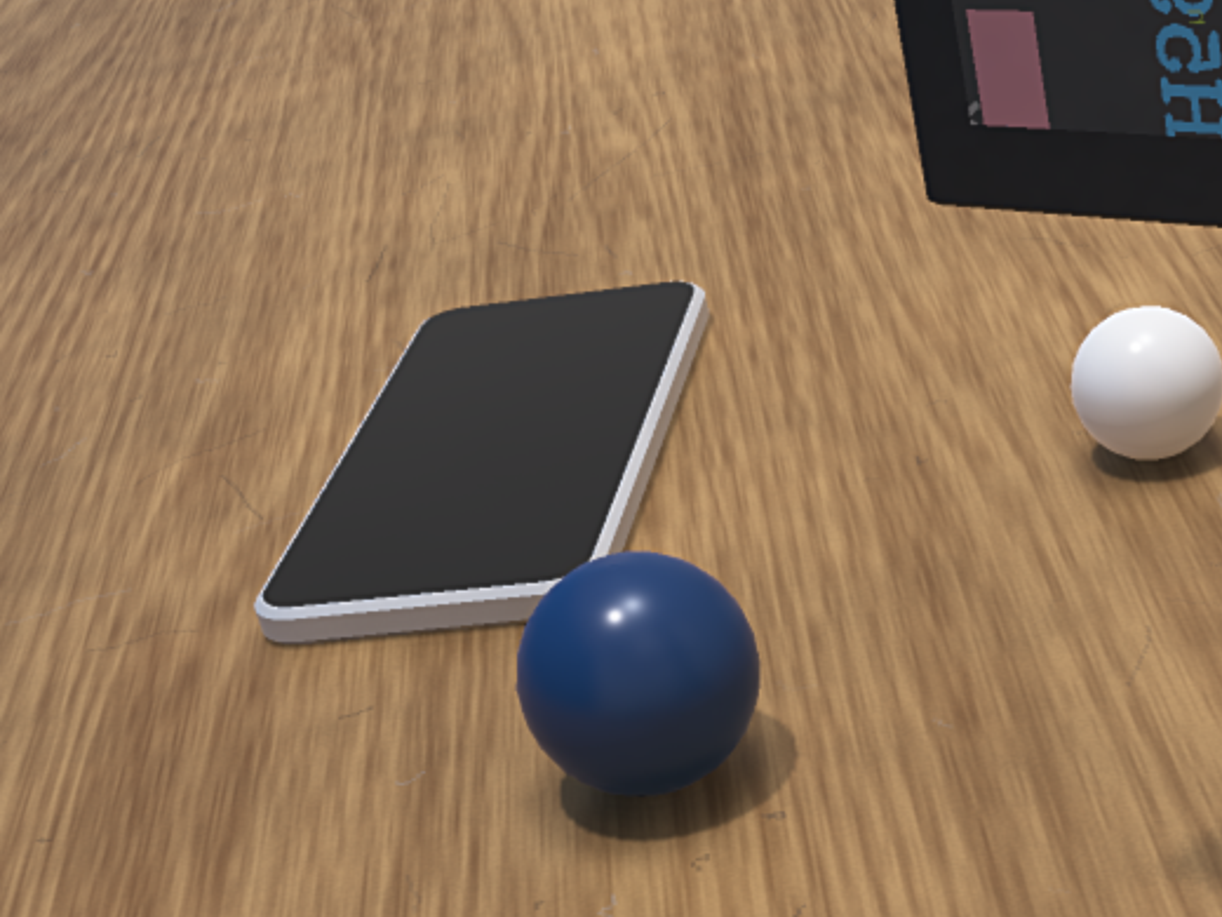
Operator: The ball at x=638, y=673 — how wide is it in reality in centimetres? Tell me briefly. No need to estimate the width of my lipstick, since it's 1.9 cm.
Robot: I'd estimate 3.9 cm.
